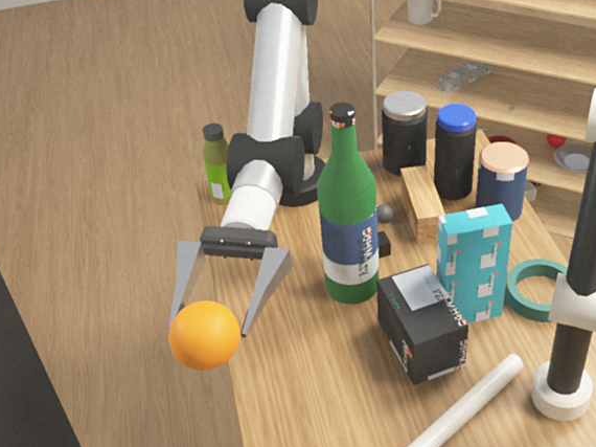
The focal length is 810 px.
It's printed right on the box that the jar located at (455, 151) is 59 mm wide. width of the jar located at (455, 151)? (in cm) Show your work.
Physical span ≈ 5.9 cm (as stated)
There's nothing to calculate: the width is 5.9 cm.
